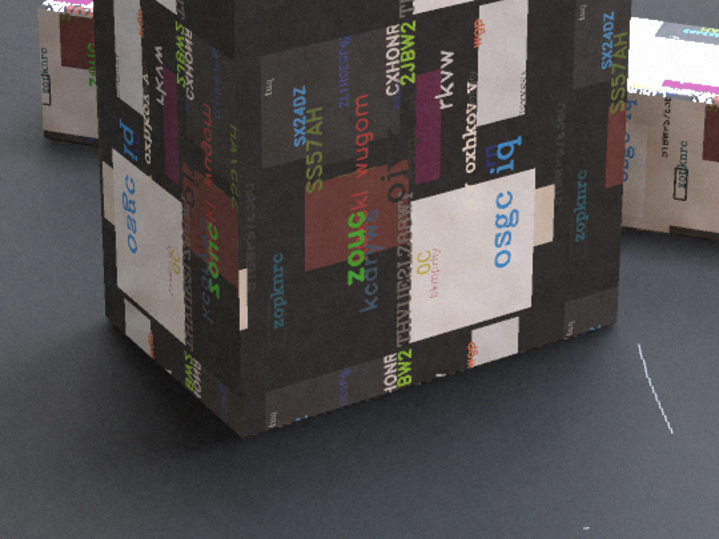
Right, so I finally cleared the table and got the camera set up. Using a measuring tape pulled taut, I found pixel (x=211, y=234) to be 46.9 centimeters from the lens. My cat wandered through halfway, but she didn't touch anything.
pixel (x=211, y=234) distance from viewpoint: 46.9 centimeters.
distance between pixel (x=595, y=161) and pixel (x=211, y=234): 7 centimeters.
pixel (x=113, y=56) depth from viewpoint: 48.5 centimeters.
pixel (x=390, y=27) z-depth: 46 centimeters.
